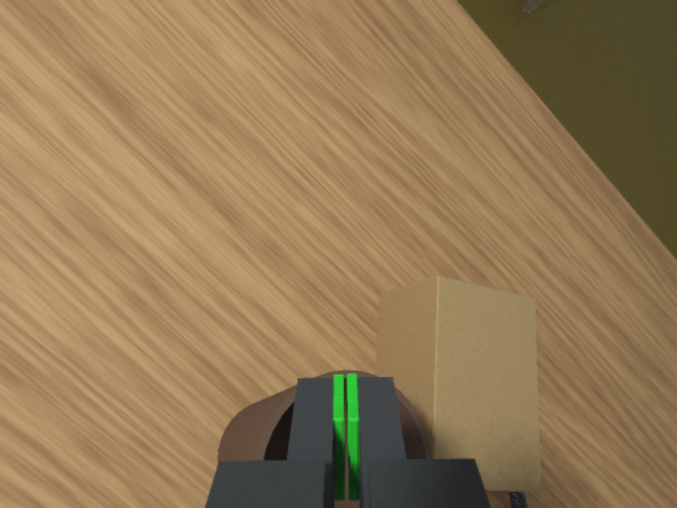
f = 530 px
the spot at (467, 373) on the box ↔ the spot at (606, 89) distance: 223.3 cm
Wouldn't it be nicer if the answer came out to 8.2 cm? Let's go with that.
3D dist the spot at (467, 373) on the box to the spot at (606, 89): 223.3 cm
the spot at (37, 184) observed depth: 24.7 cm
